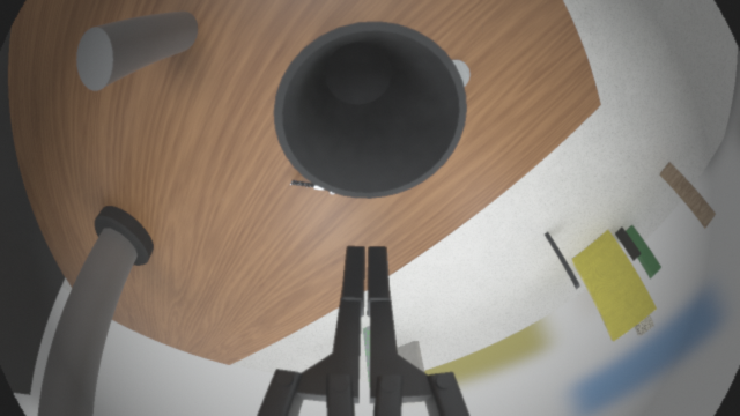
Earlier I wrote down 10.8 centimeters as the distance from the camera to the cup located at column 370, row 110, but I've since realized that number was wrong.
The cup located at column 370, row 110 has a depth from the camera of 14.4 centimeters.
